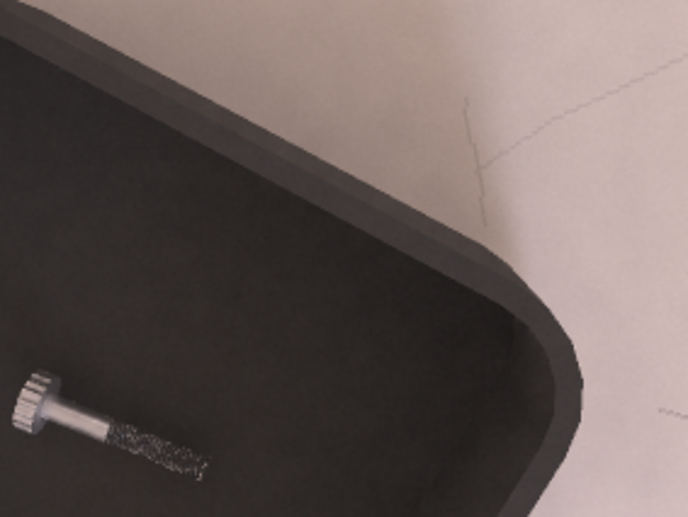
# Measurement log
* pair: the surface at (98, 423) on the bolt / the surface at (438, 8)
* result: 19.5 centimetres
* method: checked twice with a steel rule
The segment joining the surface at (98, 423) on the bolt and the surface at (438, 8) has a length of 19.5 centimetres.
